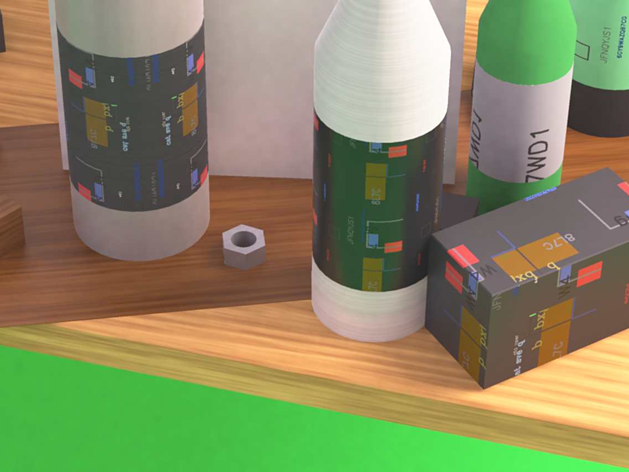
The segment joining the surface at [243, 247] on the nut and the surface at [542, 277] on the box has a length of 21.9 cm.
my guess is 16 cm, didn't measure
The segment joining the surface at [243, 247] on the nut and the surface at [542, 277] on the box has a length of 21.9 cm.
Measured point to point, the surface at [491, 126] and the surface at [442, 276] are 12 cm apart.
